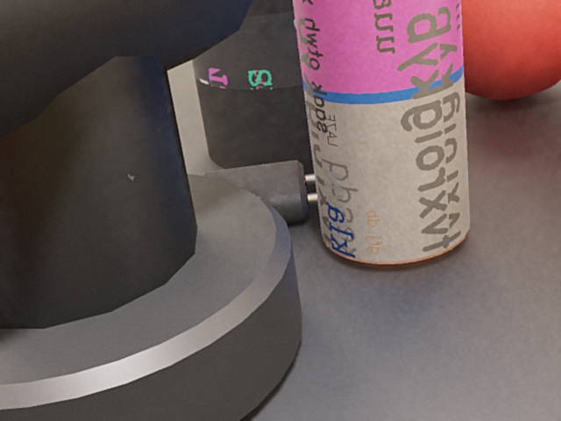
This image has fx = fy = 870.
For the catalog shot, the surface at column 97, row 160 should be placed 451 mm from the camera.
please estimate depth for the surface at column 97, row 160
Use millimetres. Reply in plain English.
Its depth is about 213 mm.
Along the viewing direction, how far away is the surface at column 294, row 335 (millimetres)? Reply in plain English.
252 mm.
